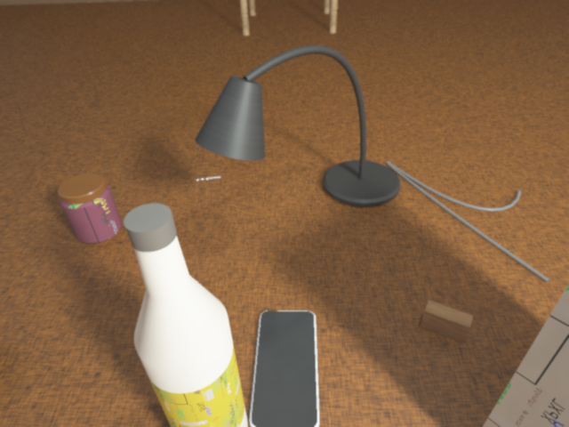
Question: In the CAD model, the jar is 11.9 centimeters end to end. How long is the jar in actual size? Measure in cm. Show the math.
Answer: Physical size = 11.9 cm (as stated)
Answer: 11.9 cm
